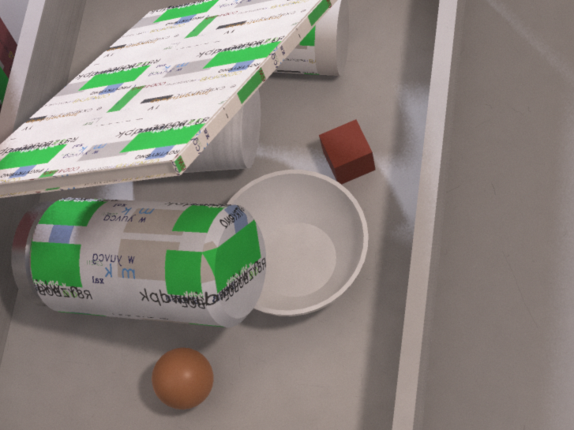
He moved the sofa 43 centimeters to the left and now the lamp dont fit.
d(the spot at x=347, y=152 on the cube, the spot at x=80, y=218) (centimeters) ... 19
